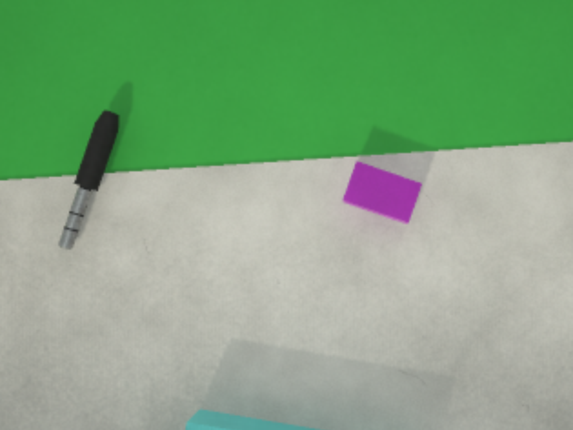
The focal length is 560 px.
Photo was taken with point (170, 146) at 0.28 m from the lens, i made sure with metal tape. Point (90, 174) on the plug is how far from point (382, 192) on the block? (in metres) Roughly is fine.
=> About 0.14 m.
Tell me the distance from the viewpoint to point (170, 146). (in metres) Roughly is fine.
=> 0.28 m.
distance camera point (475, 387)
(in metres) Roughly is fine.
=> About 0.25 m.
